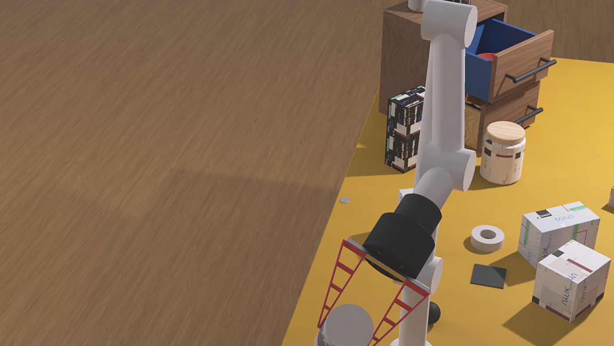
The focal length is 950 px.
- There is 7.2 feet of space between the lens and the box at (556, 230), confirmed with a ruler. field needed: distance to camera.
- It's 7.2 feet, as stated.
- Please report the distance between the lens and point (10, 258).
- The depth is 13.3 feet.
